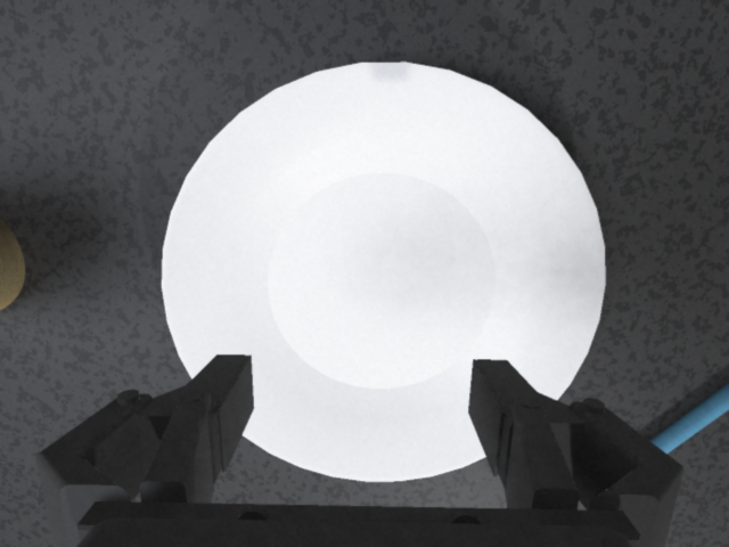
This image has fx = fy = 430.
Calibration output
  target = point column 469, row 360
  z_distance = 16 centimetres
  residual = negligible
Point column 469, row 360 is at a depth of 16 centimetres.
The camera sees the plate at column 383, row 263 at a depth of 15 centimetres.
